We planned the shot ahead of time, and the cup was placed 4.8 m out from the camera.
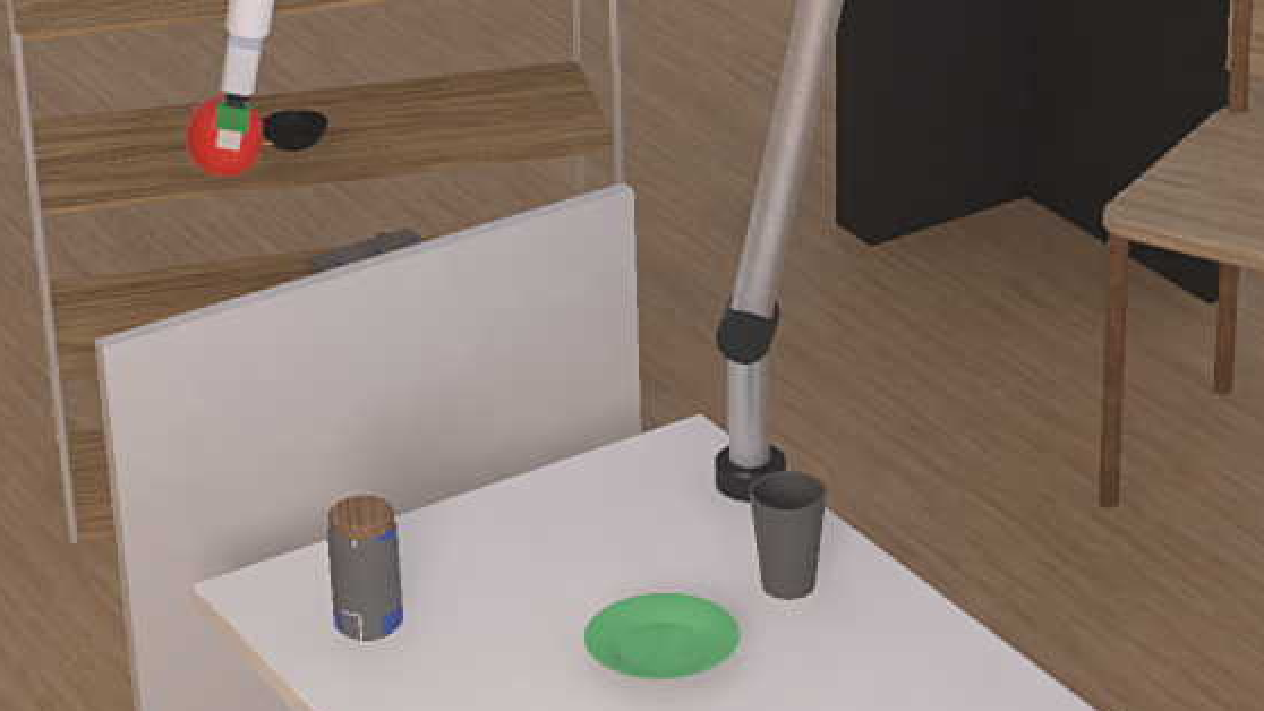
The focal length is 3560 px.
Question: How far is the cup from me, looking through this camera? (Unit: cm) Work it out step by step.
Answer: Depth ≈ 480.0 cm (your figure)
There's nothing to calculate: the depth is 480.0 cm.
